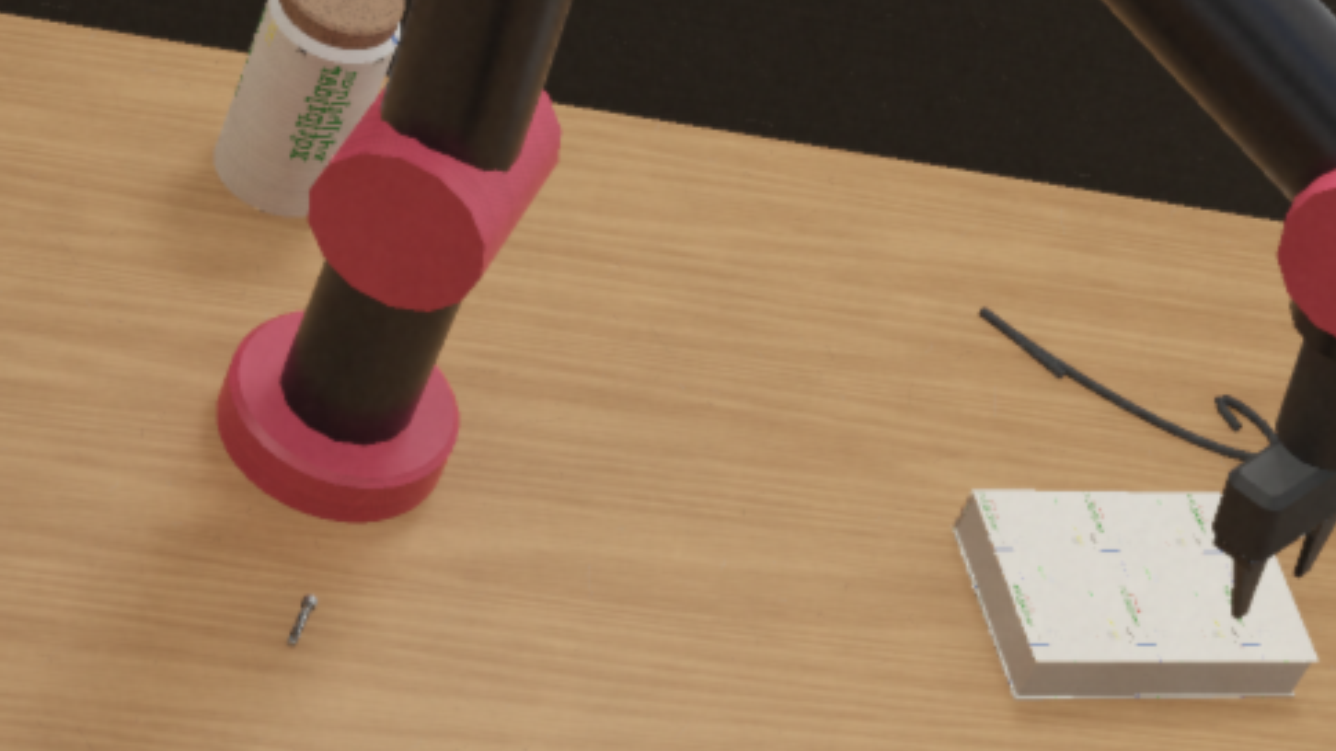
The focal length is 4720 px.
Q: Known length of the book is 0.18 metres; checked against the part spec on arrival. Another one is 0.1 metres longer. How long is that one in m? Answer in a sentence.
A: Going by the figure you gave, it's 0.28 metres.
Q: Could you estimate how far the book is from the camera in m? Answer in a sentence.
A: The depth is 2.56 metres.
